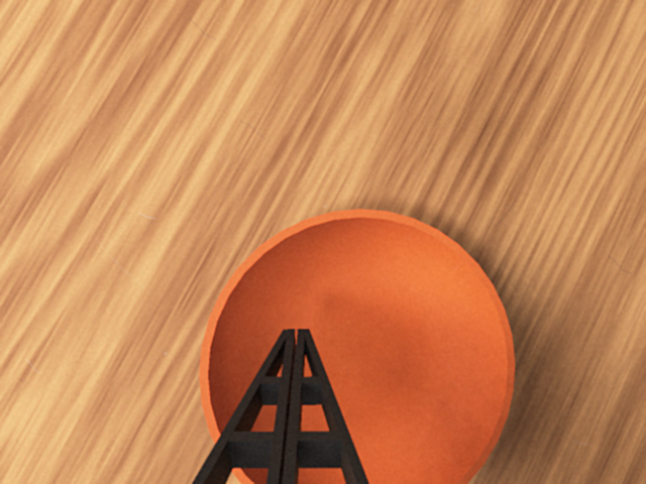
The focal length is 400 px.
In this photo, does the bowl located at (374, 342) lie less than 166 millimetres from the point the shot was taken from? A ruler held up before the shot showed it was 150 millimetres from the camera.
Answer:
Yes
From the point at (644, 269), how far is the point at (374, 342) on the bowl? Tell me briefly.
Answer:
118 millimetres
